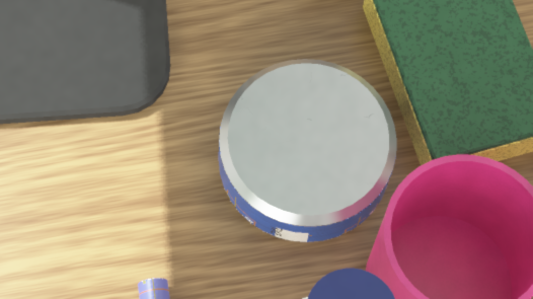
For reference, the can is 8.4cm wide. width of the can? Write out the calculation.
Real size ≈ 8.4 cm, as given
There's nothing to calculate: the width is 8.4 cm.
